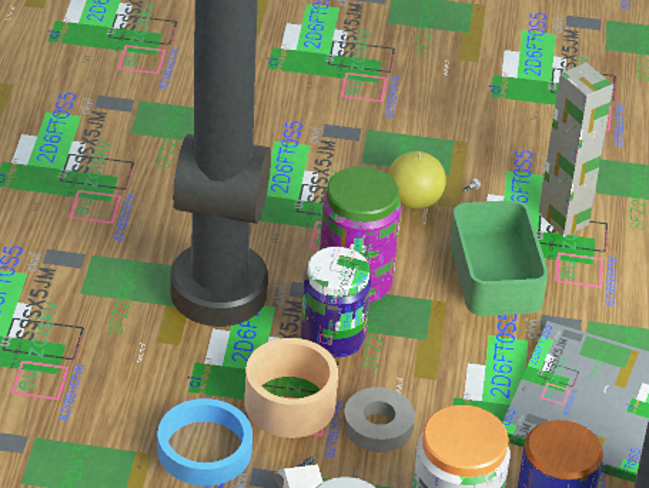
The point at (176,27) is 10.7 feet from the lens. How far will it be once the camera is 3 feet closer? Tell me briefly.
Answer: That comes to 7.7 feet.
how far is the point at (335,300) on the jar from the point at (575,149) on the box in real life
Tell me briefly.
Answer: Straight line: 1.3 feet.
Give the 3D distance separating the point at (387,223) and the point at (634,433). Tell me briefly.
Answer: I get 1.3 feet.
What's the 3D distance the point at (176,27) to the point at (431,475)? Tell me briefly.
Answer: 3.4 feet
